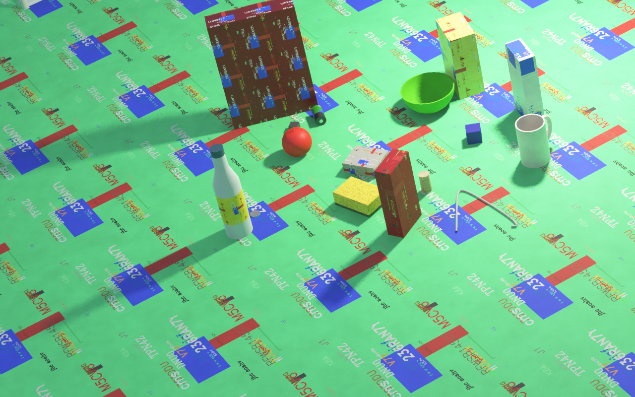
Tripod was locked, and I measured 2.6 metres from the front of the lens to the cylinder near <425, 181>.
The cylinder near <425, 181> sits 2.6 metres from the camera.
